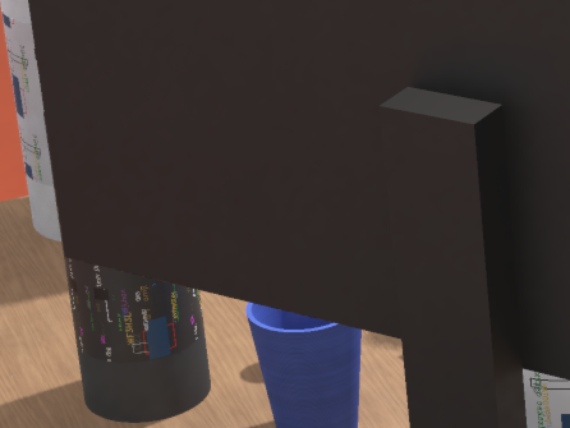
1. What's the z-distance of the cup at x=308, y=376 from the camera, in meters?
1.83 m
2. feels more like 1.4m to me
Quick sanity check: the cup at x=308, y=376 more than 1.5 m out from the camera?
Yes
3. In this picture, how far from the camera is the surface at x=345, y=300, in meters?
1.69 m
